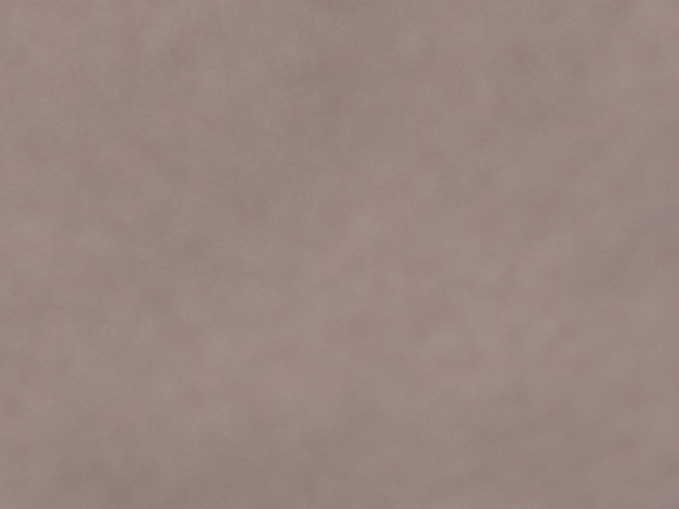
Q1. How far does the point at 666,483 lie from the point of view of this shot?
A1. 417 mm, roughly.

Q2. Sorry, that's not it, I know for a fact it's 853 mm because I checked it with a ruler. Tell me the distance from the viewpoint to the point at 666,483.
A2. From what you told me, 853 mm.

